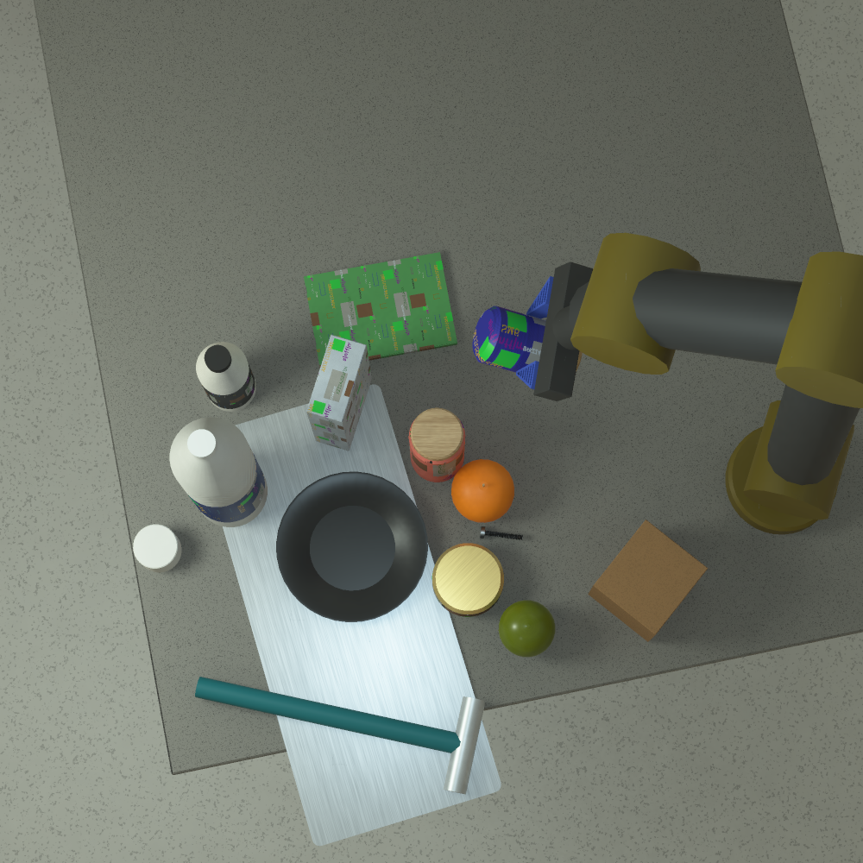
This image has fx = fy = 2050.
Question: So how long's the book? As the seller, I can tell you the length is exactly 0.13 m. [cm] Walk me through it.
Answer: Actual size = 13.0 cm, as given
So the length is 13.0 cm.
